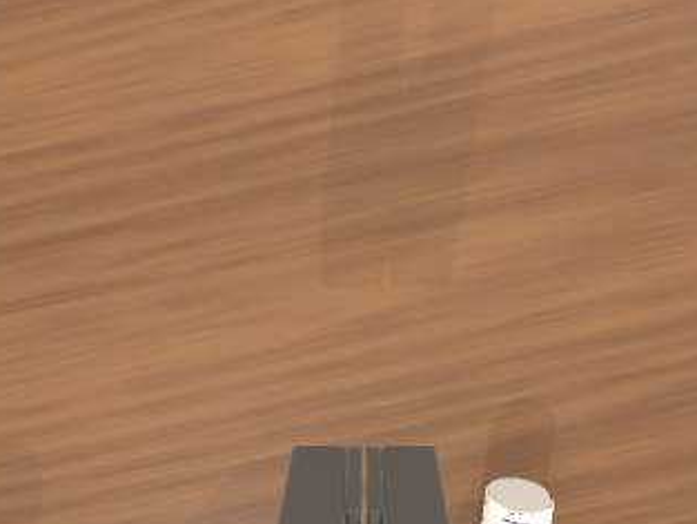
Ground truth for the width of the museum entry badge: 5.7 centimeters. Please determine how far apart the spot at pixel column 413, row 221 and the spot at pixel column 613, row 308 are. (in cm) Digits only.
4.6
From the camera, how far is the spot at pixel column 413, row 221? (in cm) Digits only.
15.6
